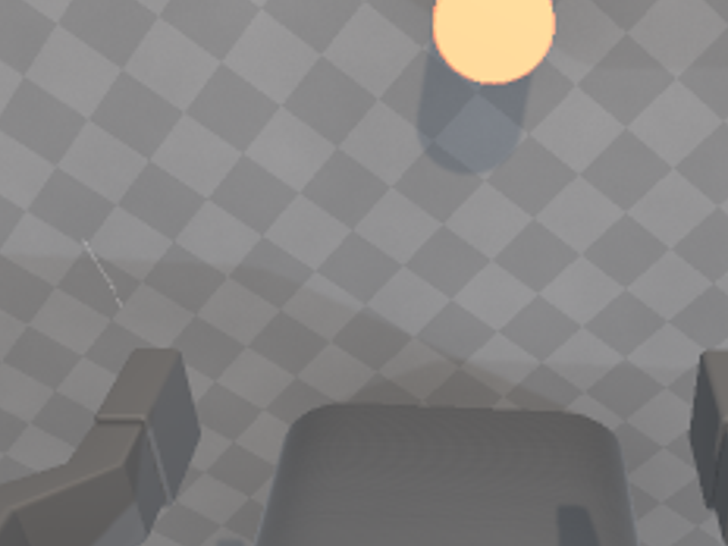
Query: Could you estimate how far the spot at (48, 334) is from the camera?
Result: approximately 10.5 inches
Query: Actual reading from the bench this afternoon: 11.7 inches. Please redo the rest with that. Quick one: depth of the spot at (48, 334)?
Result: 11.7 inches
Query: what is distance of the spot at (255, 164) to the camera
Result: approximately 10 inches
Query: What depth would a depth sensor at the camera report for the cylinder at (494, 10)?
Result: approximately 7.6 inches
